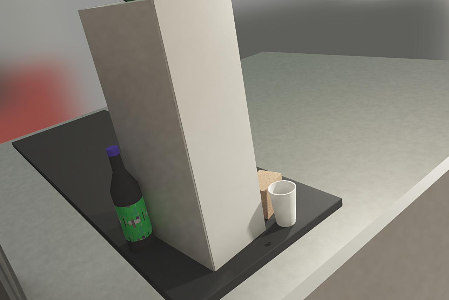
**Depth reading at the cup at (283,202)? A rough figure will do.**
Close to 100 centimetres.

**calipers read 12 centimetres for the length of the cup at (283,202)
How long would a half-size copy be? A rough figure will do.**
It works out to 6 centimetres.

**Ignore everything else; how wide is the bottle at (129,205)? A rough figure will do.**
7 centimetres wide.

